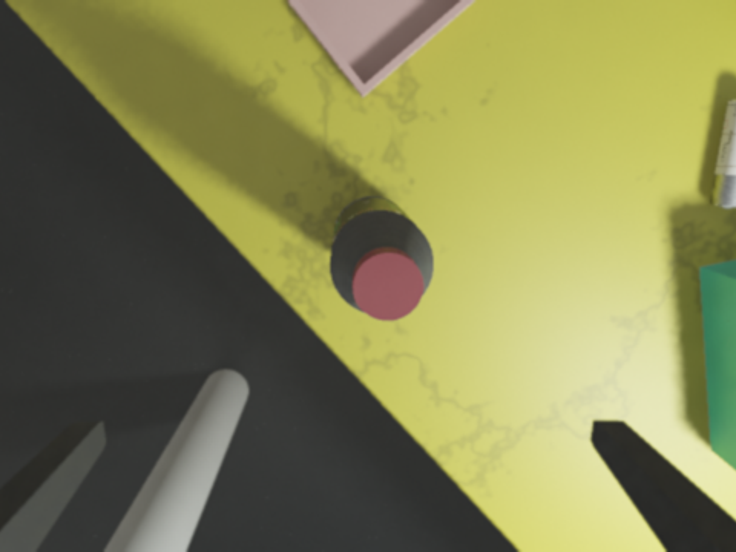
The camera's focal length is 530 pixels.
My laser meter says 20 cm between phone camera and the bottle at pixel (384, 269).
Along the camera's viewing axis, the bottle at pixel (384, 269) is 20 cm out.
